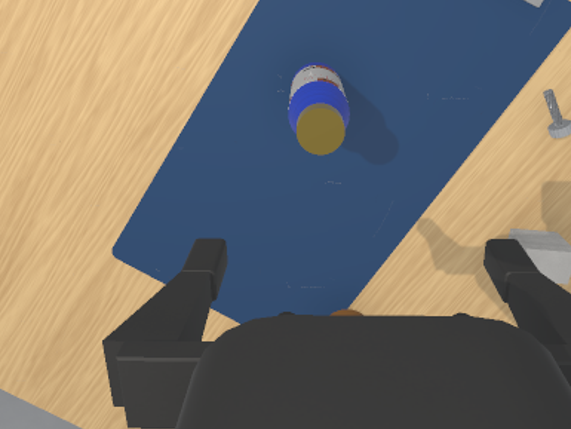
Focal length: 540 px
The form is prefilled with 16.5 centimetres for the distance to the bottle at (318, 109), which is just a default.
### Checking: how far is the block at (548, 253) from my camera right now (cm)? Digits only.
46.4

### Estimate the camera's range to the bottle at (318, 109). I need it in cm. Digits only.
31.9

